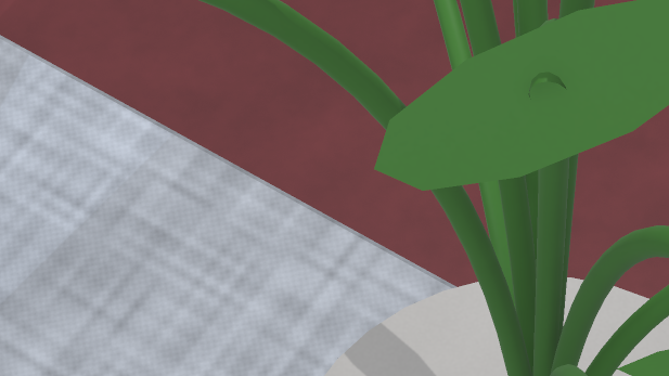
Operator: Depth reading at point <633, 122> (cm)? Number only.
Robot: 20.3
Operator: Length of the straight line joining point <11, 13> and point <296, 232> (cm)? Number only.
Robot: 125.7
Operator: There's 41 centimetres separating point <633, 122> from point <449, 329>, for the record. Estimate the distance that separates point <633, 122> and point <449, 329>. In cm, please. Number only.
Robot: 41
